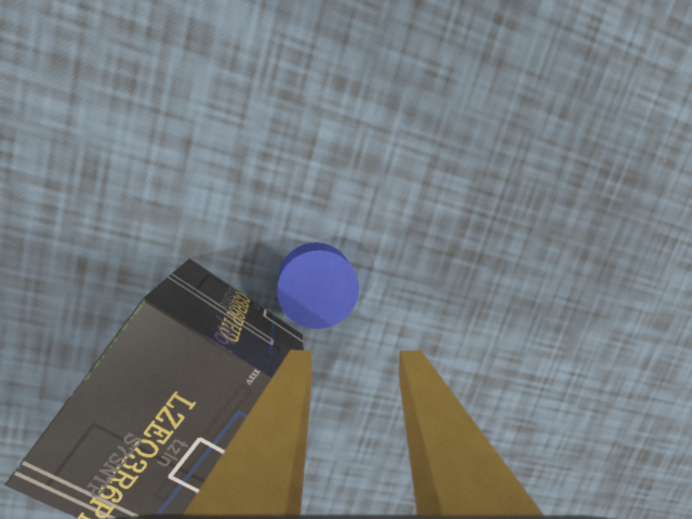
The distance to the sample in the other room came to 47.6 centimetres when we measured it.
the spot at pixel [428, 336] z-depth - 26.4 centimetres
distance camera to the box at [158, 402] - 16.7 centimetres
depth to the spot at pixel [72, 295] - 22.6 centimetres
